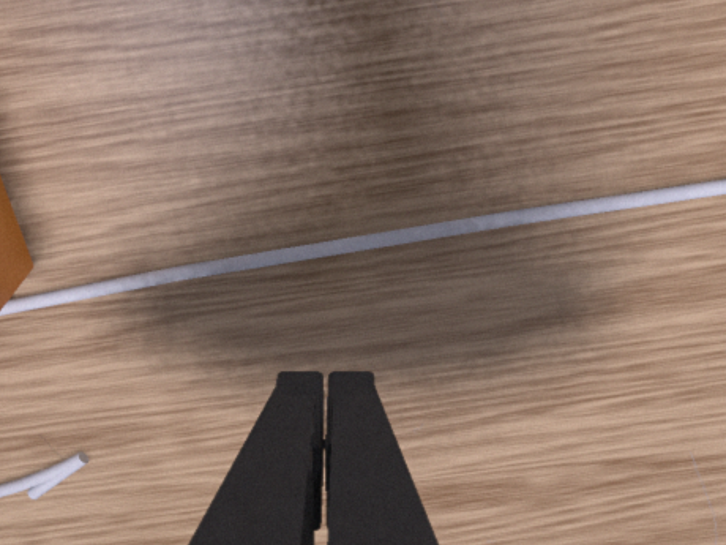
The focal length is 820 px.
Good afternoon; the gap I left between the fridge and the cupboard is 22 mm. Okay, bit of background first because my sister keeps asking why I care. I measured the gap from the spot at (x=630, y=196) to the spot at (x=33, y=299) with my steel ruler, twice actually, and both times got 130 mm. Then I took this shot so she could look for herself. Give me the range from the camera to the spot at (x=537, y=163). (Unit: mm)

approximately 172 mm

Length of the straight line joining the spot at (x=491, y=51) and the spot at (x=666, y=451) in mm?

approximately 111 mm

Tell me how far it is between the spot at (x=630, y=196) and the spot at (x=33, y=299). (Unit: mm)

130 mm

